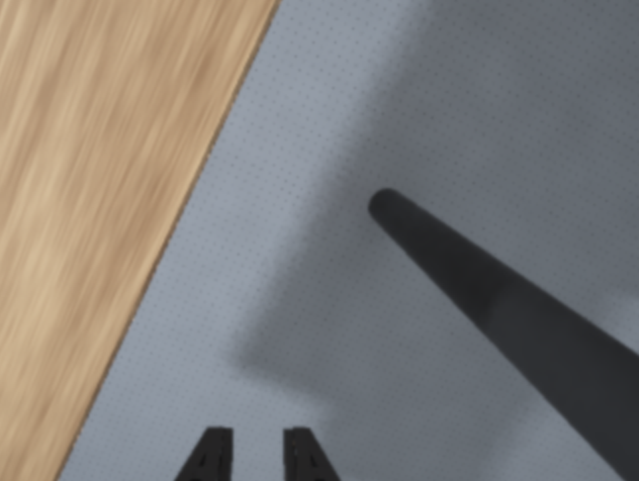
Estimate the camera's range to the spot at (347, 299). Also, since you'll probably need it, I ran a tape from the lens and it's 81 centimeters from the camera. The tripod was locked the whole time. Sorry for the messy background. 81 centimeters
